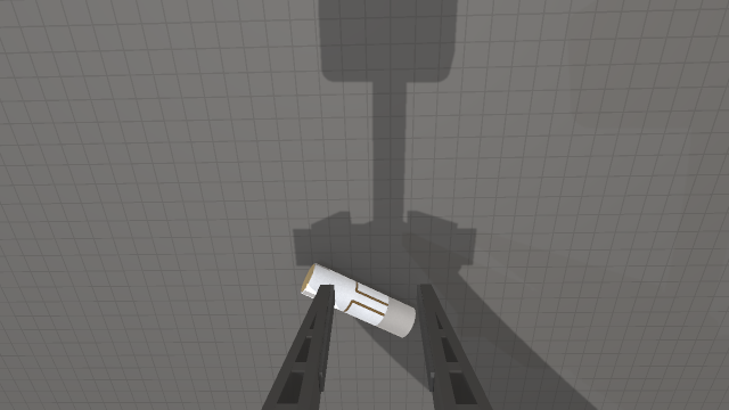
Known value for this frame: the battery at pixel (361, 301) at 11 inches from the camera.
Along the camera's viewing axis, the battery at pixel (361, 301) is 11 inches out.
